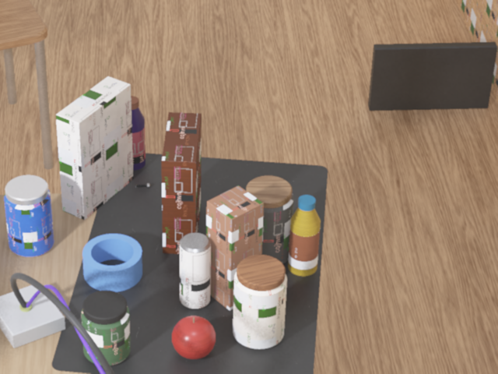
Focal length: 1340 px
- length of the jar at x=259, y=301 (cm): 16
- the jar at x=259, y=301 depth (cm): 219
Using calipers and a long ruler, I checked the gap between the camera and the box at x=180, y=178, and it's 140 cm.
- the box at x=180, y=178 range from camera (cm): 140
